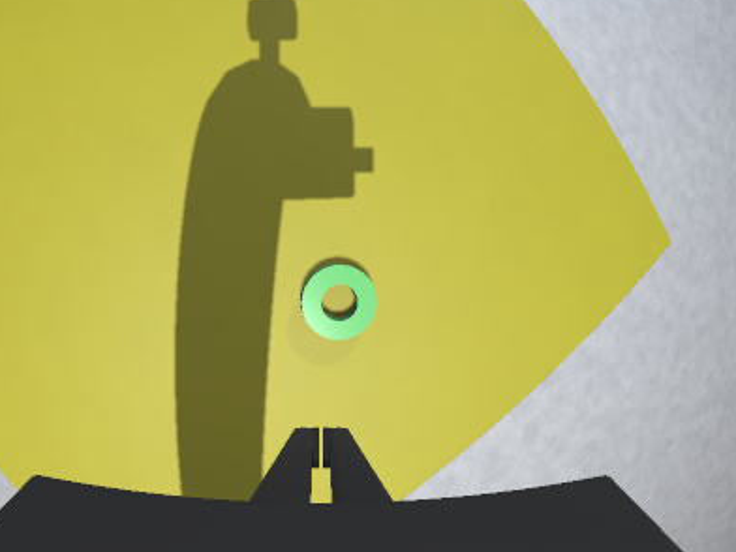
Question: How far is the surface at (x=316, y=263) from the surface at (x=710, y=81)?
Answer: 80.3 in

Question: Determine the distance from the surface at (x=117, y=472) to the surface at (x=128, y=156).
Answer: 12 in

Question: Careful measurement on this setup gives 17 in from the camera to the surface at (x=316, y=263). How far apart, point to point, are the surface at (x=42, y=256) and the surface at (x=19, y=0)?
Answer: 10.3 in

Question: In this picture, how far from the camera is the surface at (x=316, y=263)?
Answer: 17 in

